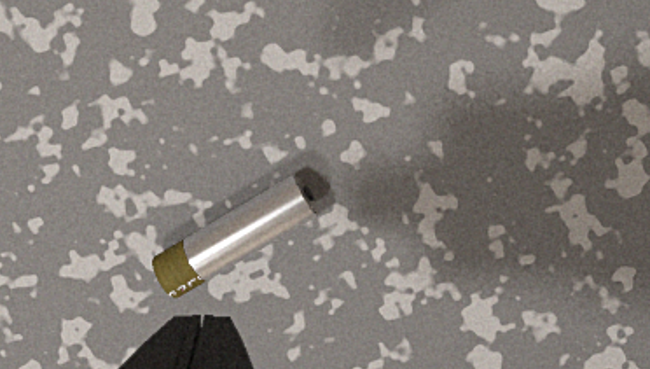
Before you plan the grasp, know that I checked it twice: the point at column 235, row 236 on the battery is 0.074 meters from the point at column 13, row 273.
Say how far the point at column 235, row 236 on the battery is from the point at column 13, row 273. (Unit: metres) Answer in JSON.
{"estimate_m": 0.074}
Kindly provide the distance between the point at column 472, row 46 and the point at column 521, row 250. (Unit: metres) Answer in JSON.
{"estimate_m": 0.066}
